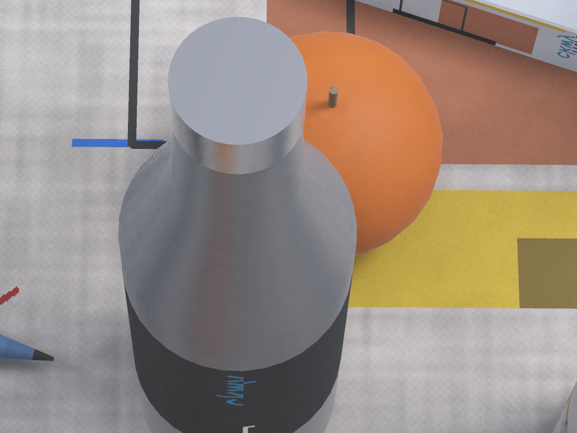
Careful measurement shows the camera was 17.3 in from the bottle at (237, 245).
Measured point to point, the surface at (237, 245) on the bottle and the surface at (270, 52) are 1.9 in apart.
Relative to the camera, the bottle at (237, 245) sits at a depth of 17.3 in.
